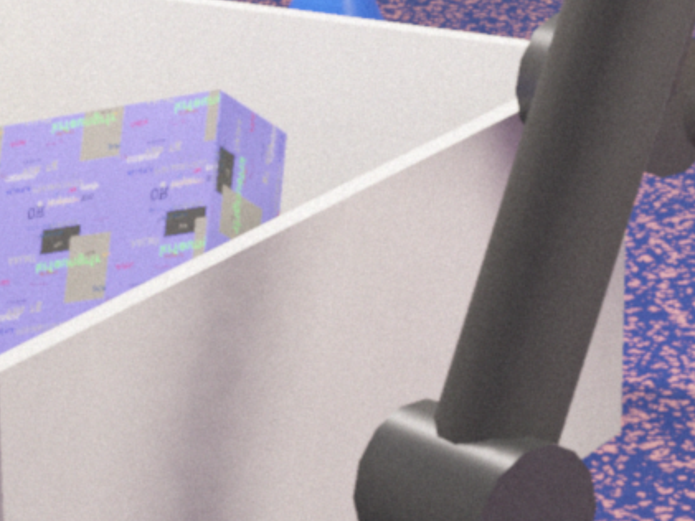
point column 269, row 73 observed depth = 2.1 m
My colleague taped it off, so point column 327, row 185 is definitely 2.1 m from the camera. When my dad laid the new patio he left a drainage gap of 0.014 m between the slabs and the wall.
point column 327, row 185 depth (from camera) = 2.1 m
